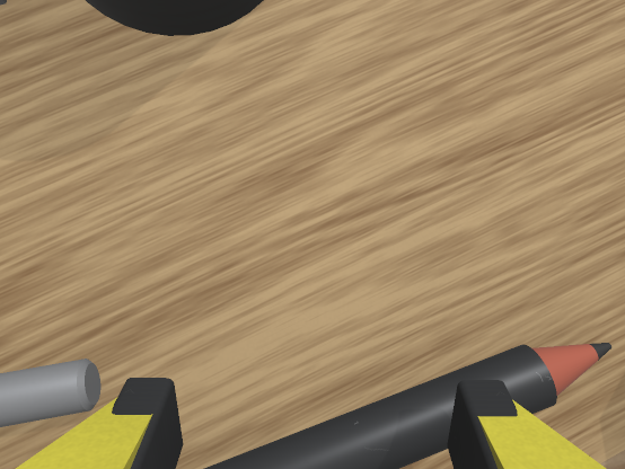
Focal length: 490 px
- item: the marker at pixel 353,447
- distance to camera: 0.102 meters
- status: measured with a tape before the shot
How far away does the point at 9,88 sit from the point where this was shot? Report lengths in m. The depth is 0.115 meters.
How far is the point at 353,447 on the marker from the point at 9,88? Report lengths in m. It comes to 0.111 meters.
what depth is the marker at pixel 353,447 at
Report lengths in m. The answer is 0.102 meters.
